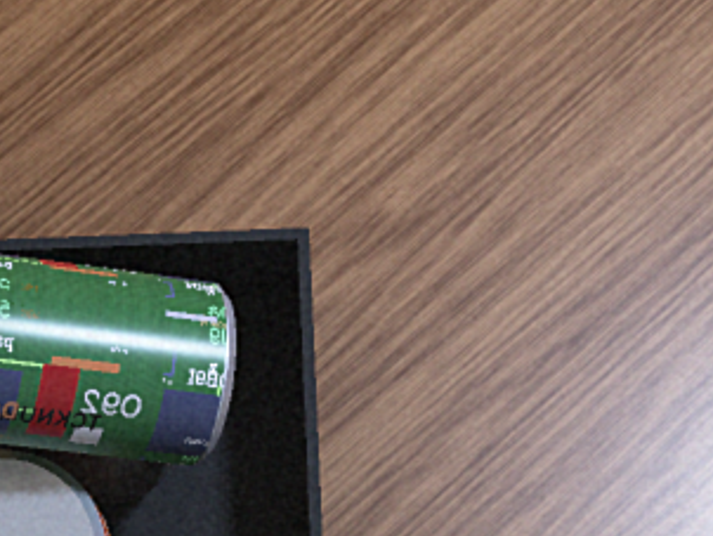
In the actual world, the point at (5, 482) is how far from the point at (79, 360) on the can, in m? Looks like 0.08 metres.
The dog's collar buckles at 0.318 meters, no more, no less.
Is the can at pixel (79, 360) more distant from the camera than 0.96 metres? Yes
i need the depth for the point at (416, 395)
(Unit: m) Roughly 1.63 metres.
